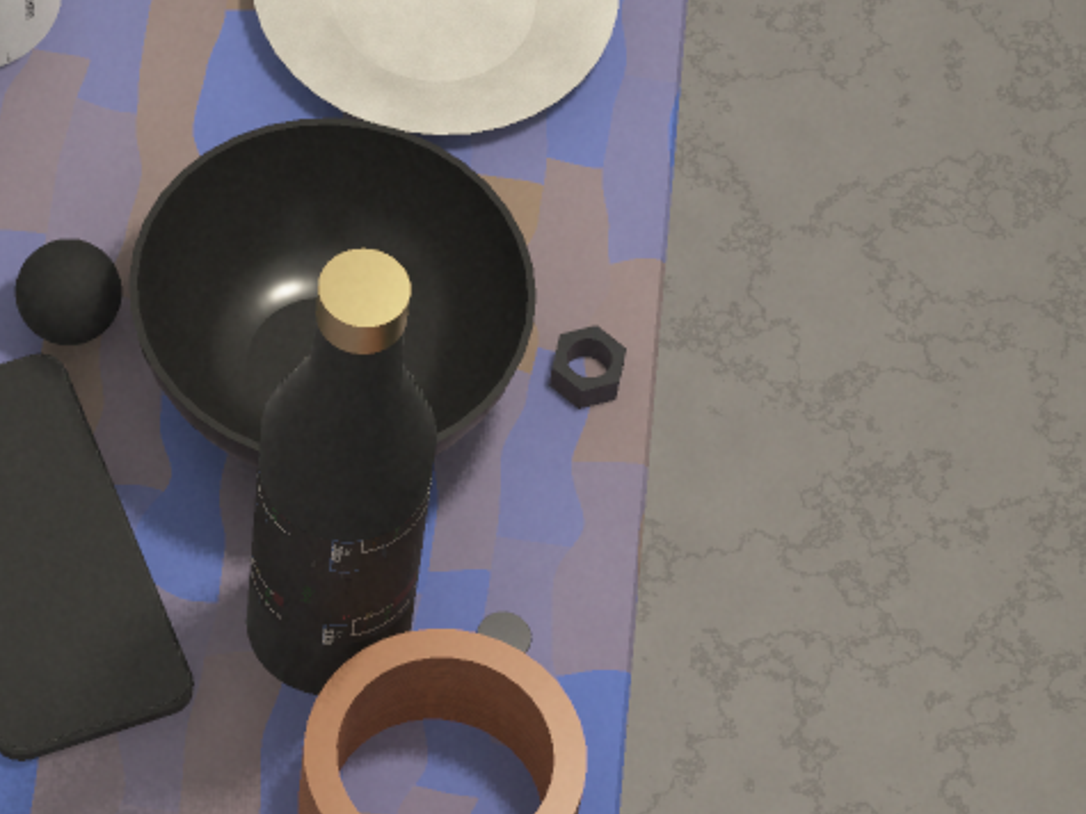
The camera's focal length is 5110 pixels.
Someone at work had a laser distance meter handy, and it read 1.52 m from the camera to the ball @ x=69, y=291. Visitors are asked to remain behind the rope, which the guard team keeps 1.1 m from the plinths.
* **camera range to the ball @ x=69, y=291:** 1.52 m
